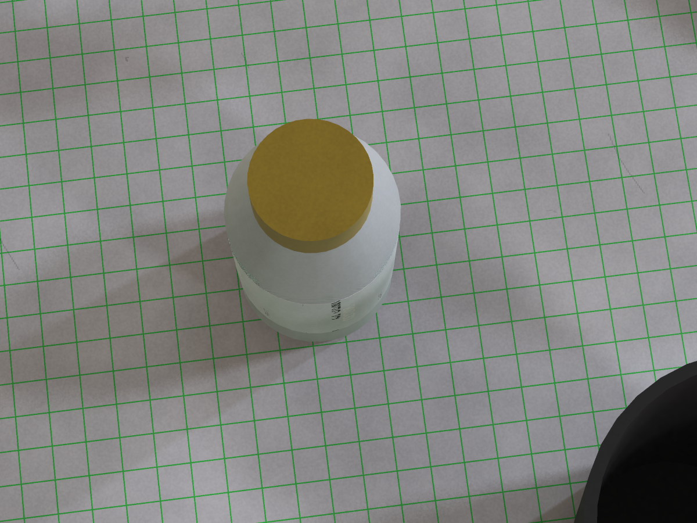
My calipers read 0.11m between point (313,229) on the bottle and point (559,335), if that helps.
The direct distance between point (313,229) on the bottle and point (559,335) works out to 0.11m.
